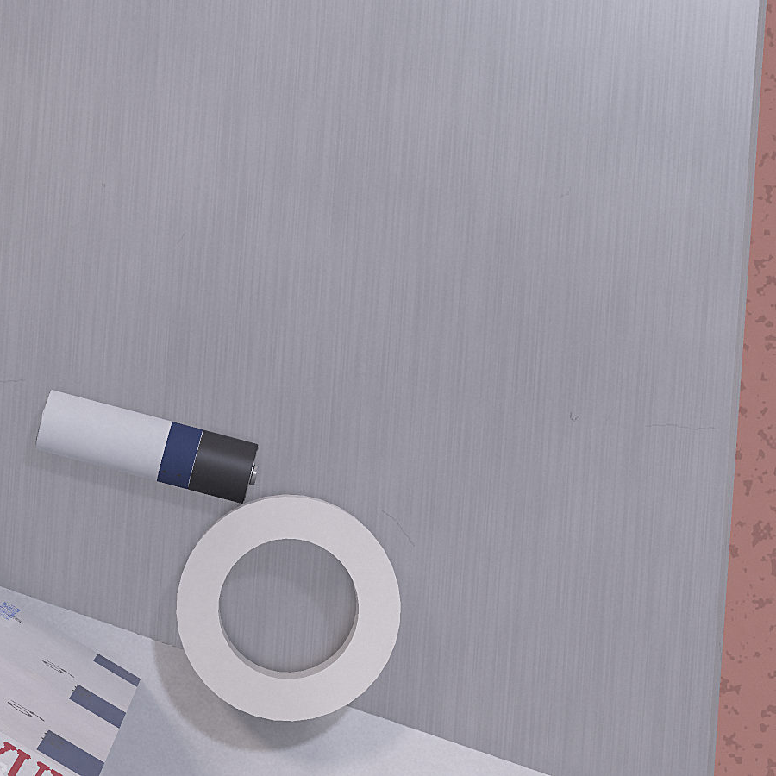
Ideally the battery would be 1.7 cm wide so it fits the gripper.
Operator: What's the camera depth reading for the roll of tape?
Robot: 74.9 cm
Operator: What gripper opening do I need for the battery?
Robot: 1.4 cm
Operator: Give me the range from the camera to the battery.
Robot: 75.6 cm
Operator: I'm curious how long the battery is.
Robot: 5.1 cm
